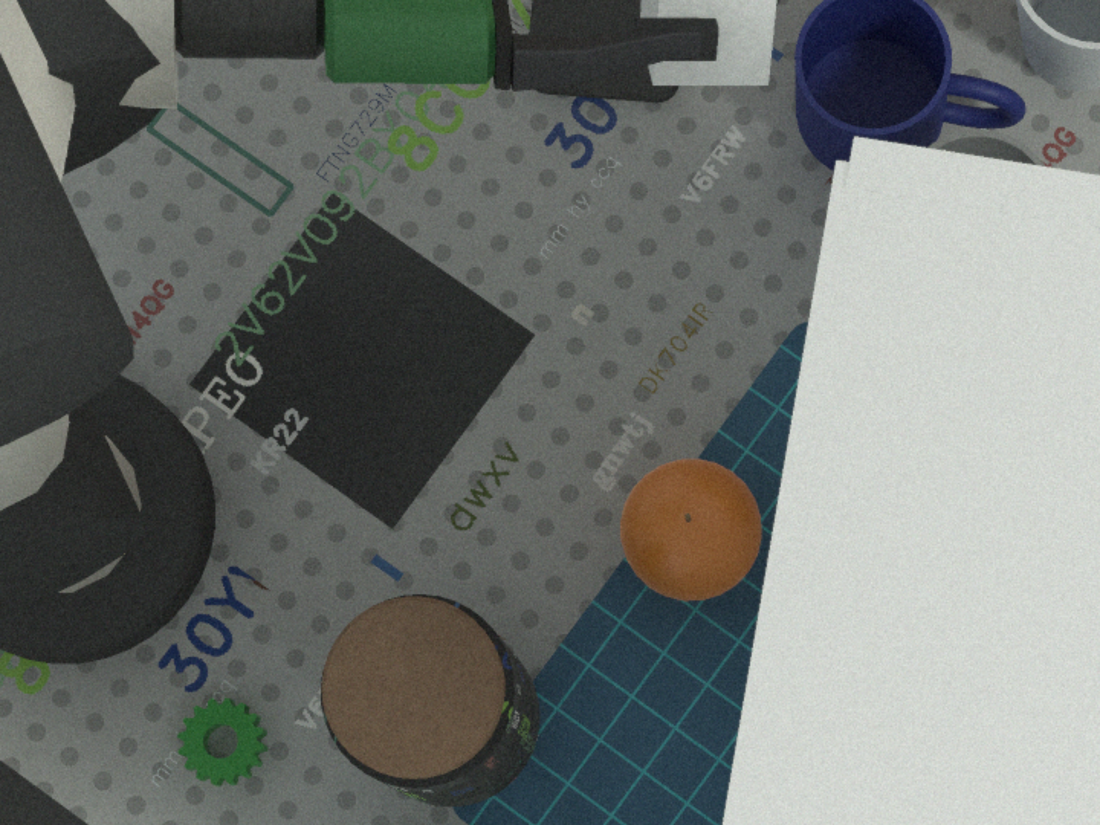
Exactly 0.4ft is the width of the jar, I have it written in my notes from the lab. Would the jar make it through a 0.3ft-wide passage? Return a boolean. False
